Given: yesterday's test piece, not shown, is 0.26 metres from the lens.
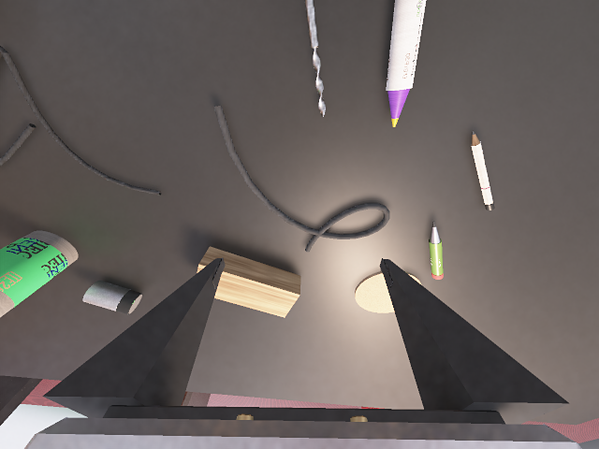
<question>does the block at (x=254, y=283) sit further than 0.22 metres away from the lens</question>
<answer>Yes</answer>
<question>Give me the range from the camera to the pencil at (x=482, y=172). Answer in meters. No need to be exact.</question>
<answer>Around 0.19 metres</answer>
